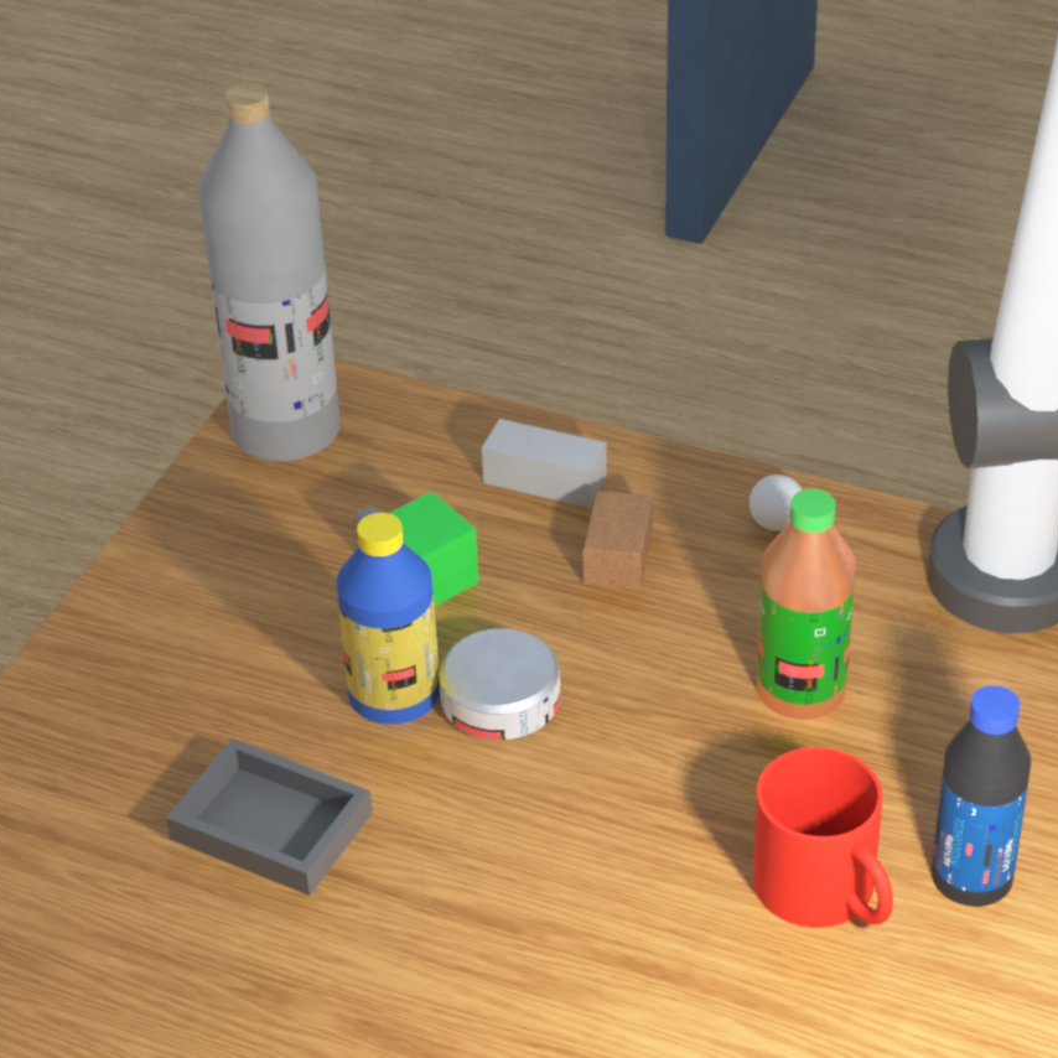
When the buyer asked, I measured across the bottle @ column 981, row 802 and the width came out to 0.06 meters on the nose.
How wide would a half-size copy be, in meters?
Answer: 0.03 meters
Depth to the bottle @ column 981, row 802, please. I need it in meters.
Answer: 1.79 meters
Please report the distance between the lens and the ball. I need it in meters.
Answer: 2.14 meters
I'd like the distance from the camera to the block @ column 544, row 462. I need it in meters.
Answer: 2.19 meters
